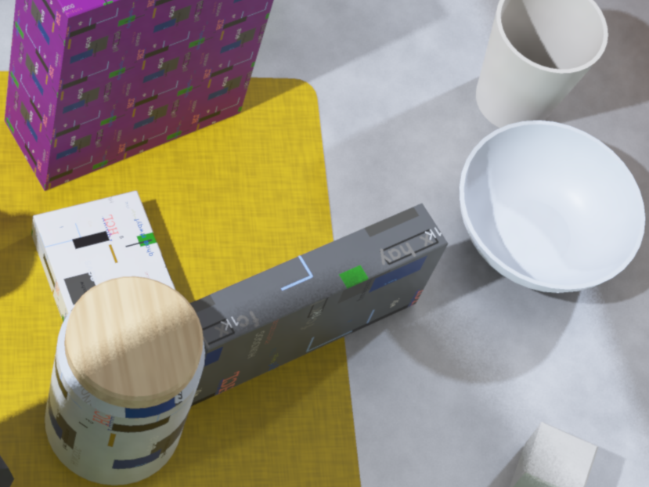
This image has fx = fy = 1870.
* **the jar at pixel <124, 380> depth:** 109 centimetres.
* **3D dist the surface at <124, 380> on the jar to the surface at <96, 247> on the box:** 18.1 centimetres.
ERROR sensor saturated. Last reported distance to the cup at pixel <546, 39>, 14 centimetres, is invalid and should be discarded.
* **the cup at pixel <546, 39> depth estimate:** 138.6 centimetres.
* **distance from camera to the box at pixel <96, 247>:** 125 centimetres.
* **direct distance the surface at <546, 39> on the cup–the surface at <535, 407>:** 28.2 centimetres.
